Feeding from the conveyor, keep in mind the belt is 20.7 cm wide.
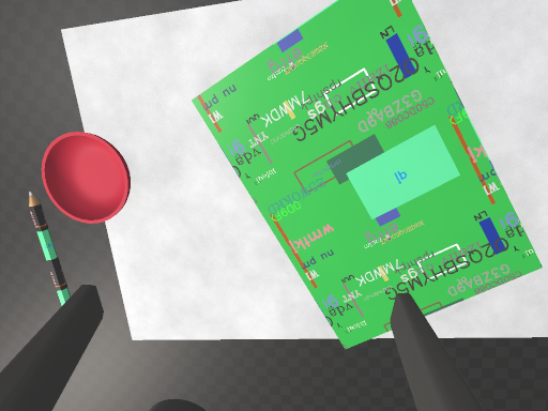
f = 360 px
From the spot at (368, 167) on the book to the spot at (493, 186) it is 9 cm.
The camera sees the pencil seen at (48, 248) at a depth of 36.3 cm.
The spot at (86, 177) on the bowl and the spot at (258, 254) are 17.7 cm apart.
